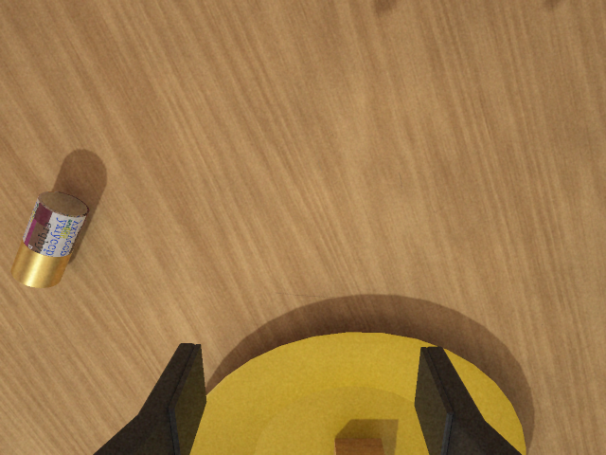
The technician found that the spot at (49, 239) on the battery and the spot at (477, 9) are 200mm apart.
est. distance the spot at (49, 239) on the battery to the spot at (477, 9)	200mm
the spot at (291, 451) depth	240mm
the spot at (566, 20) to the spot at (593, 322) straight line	148mm
